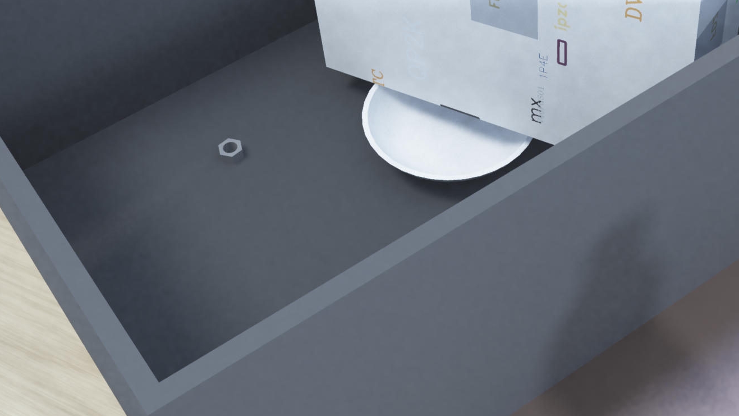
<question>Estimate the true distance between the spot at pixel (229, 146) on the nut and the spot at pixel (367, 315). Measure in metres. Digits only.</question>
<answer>0.275</answer>
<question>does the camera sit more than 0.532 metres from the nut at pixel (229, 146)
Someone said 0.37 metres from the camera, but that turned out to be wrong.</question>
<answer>Yes</answer>
